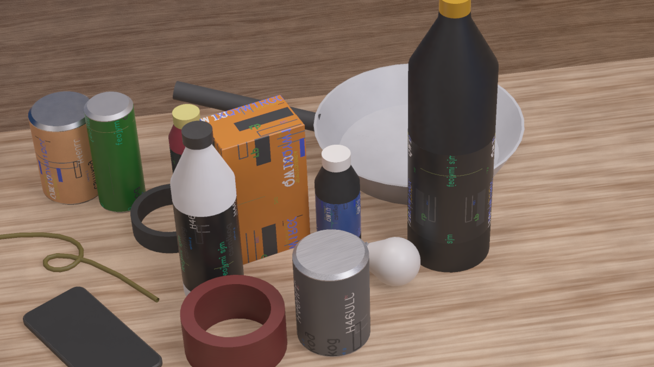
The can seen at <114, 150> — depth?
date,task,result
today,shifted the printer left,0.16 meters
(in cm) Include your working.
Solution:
True size ≈ 5.2 cm
Opposite edges: (91, 156), (139, 148)
Apparent size = √((139 − 91)² + (156 − 148)²) = 49 px
Focal length ≈ 1460 px
Distance from the camera = focal length × true size ÷ apparent size = 1460 × 5.2 ÷ 49 = 154.9 cm
